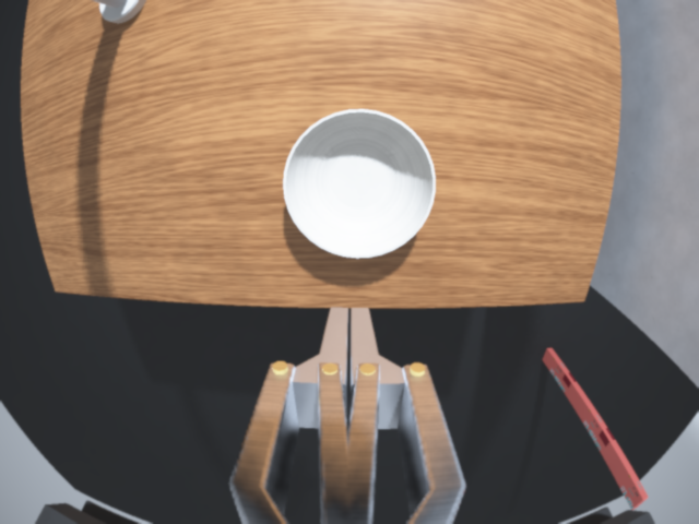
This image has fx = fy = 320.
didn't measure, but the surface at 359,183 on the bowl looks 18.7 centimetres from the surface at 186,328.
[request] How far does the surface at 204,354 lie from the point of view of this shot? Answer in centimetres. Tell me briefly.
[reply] About 138.4 centimetres from the camera.
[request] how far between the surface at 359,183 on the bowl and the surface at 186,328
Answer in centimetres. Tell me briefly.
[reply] 127.1 centimetres or so.
